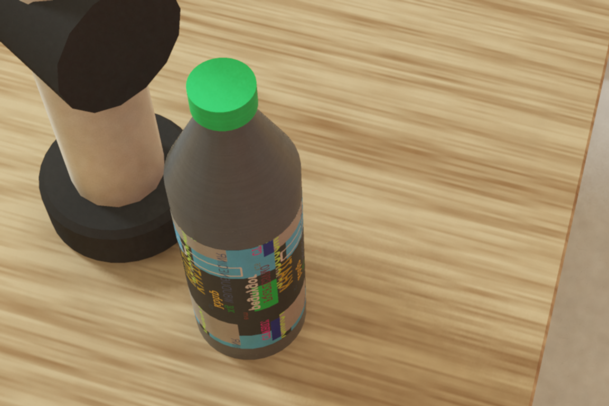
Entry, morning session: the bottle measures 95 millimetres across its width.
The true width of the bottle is 95 millimetres.
